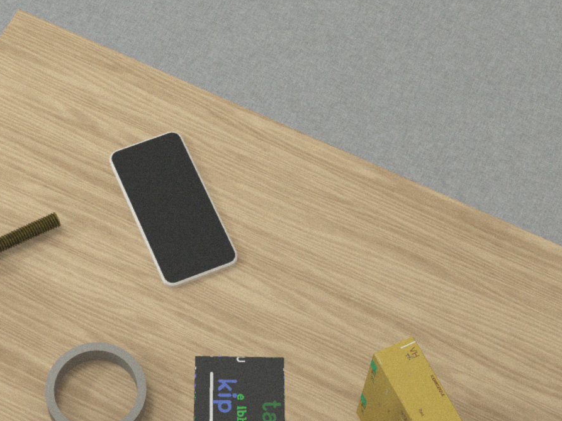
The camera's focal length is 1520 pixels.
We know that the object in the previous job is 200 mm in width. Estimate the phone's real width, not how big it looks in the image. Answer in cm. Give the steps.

Depth ≈ 148.7 cm
Opposite edges: (137, 224), (208, 193)
Span in the image = √((208 − 137)² + (224 − 193)²) = 77 px
Real span = depth × span in the image / focal length = 148.7 × 77 / 1520 = 7.5 cm
